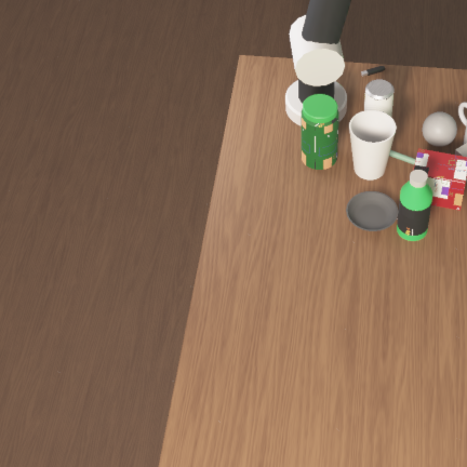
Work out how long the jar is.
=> Approx. 0.15 m.
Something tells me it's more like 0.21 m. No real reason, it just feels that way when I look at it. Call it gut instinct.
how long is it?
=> Approx. 0.15 m.
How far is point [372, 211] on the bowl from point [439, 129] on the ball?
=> Approx. 0.21 m.
